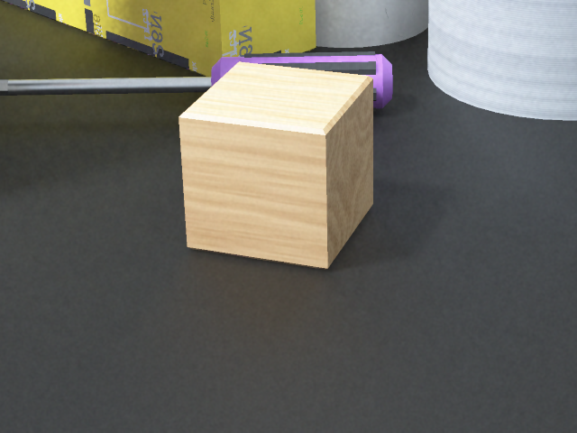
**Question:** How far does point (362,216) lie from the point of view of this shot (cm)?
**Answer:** 38

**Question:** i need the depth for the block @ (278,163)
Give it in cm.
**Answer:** 35

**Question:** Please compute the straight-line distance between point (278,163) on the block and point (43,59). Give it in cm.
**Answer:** 17

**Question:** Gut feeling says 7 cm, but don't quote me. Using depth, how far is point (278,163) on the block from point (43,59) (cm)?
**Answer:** 17

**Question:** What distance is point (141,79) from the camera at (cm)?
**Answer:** 44

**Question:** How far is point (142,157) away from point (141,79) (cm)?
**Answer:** 3

